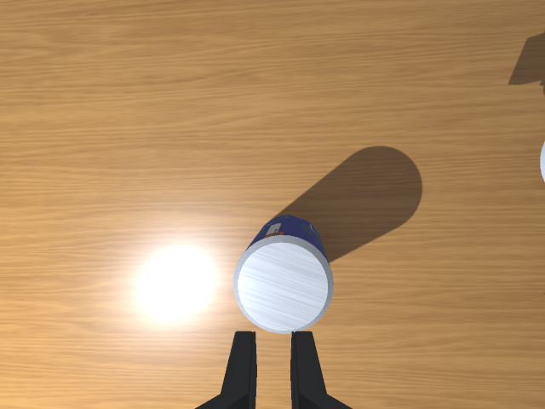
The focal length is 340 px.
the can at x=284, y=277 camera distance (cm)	21.7
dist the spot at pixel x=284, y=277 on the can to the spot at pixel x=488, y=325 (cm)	24.2
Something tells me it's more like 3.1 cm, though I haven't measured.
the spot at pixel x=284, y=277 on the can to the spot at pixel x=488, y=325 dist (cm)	24.2
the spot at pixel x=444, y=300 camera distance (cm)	33.1
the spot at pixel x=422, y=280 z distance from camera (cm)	33.1
